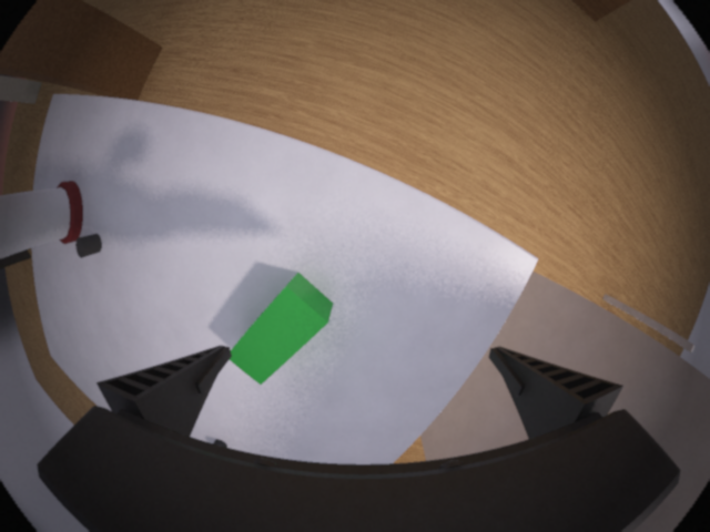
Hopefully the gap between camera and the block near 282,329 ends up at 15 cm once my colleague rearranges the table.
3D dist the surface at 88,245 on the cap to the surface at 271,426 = 32.1 cm
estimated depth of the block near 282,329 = 18.8 cm
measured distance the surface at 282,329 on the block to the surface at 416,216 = 13.8 cm
